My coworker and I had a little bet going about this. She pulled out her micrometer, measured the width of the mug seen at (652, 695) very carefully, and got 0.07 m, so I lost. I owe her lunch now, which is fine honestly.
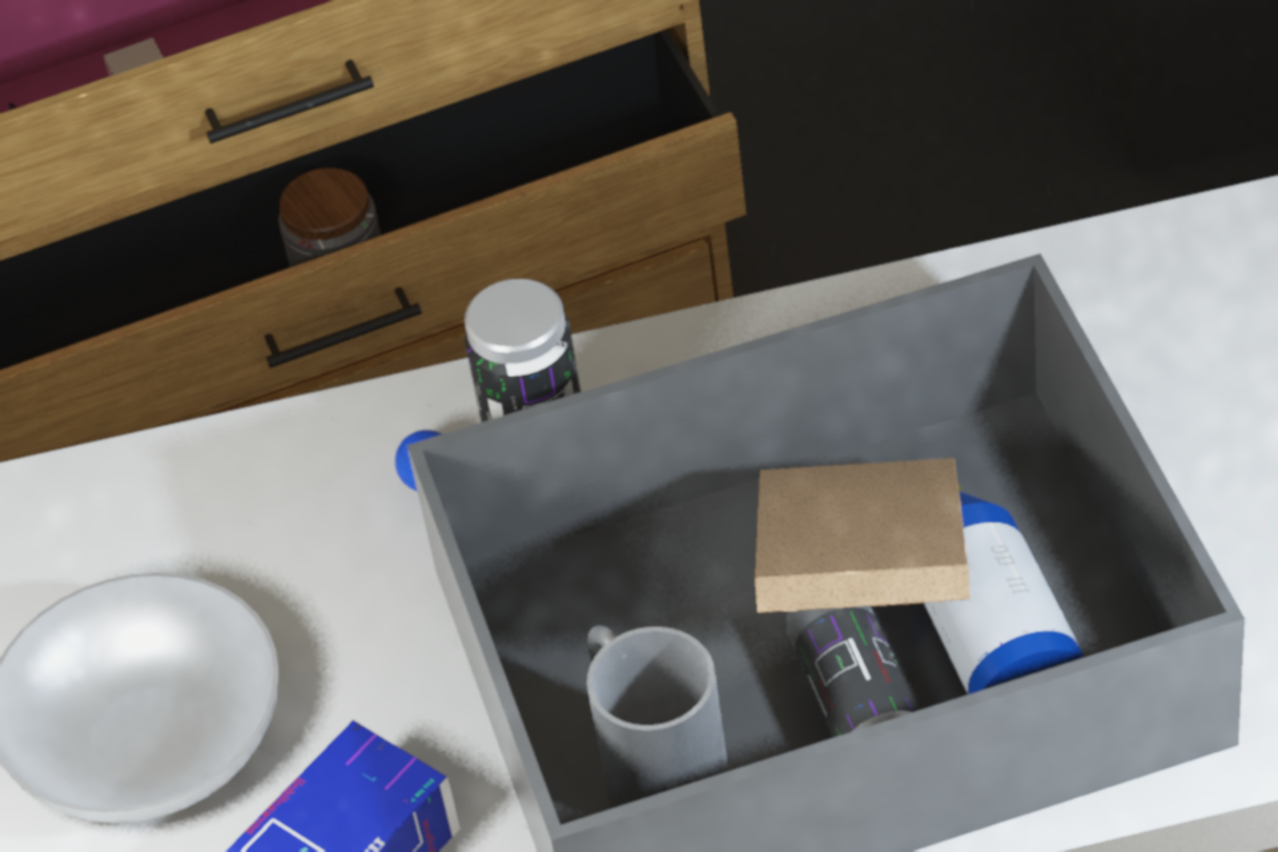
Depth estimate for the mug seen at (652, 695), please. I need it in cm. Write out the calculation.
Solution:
Physical span ≈ 7.0 cm (as stated)
Edge pixels: (594, 719), (716, 696)
Apparent span = √((716 - 594)² + (719 - 696)²) = 124 px
Focal length ≈ 3500 px
Depth = focal length · physical span / apparent span = 3500 · 7.0 / 124 = 197.6 cm
